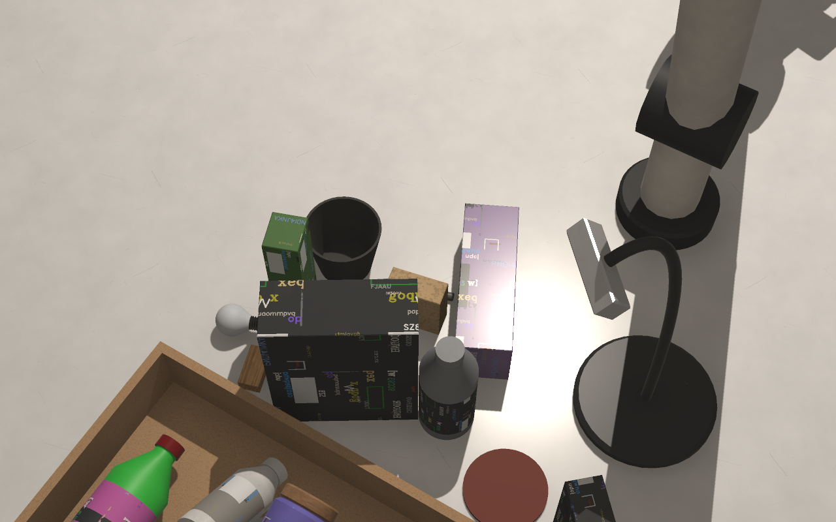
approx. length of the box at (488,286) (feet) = 0.7
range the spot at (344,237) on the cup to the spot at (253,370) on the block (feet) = 0.7
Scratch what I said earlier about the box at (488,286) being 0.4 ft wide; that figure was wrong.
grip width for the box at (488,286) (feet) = 0.2
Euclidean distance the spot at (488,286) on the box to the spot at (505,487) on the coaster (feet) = 0.7
